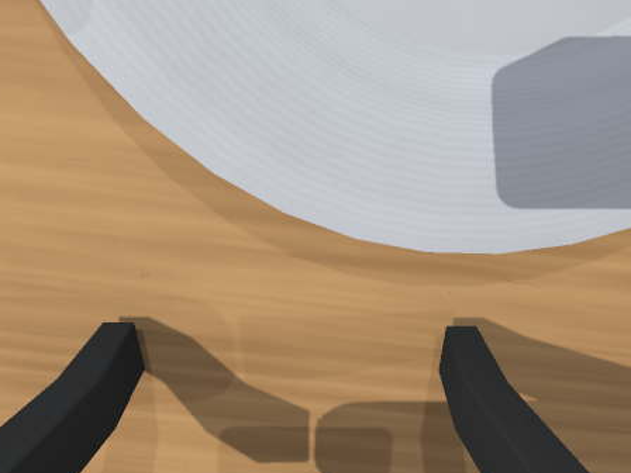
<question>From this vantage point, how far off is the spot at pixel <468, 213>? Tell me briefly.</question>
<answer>Maybe 11 cm.</answer>
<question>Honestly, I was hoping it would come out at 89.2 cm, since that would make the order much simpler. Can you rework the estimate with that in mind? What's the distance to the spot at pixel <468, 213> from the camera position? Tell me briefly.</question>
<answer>11 cm.</answer>
